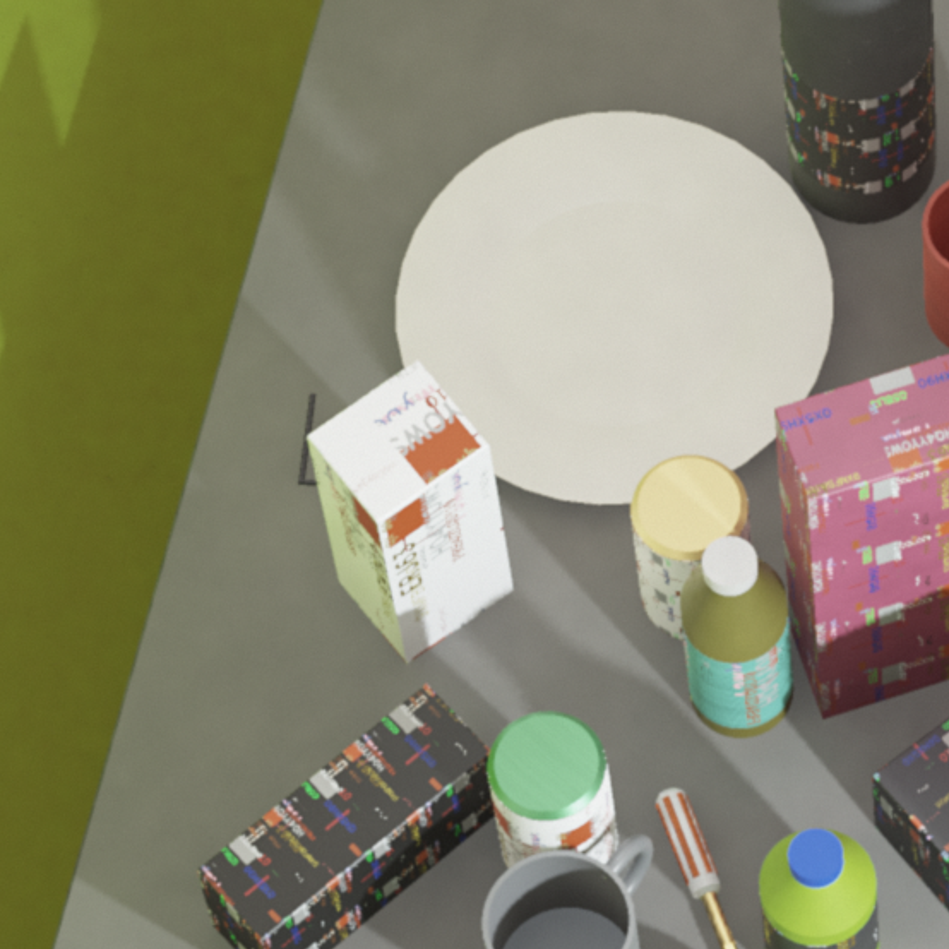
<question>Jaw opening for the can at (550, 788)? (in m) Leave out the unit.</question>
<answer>0.07</answer>
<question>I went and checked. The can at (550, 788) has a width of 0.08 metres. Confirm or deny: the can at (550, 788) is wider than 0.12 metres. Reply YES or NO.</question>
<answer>NO</answer>
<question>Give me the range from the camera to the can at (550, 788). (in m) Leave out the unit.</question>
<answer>4.65</answer>
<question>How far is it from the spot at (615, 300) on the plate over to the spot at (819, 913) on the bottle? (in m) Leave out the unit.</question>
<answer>0.56</answer>
